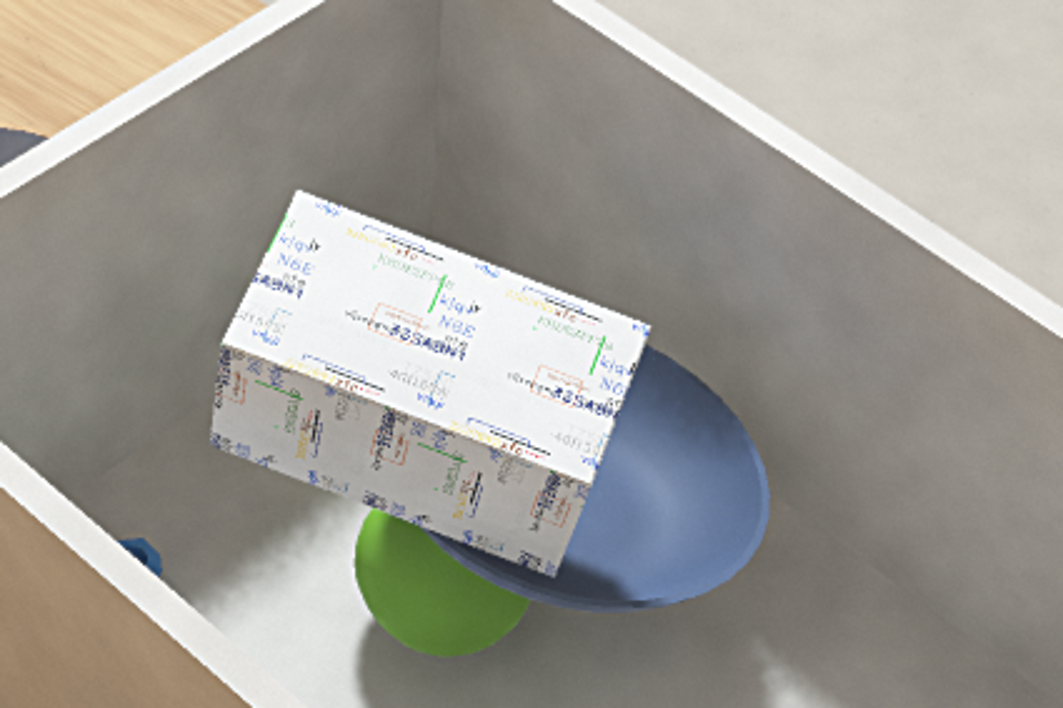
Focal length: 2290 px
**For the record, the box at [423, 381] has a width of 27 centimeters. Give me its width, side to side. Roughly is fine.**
27 centimeters

